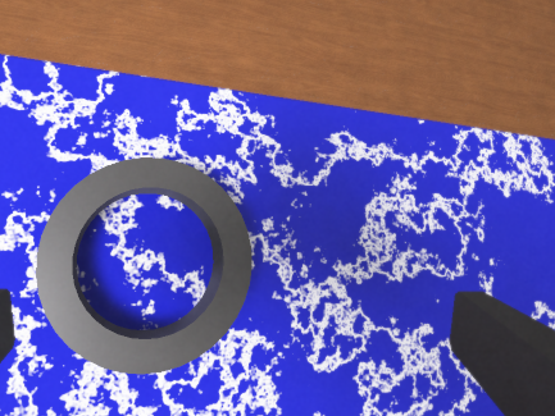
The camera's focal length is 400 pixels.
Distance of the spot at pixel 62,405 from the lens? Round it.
0.2 meters
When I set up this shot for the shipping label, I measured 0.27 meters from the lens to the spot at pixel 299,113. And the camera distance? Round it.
0.27 meters
